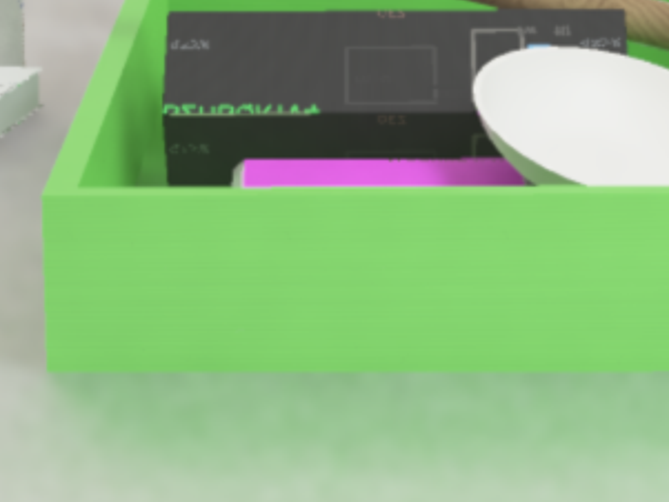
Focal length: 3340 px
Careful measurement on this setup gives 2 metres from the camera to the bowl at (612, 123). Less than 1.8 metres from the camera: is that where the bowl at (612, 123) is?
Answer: no
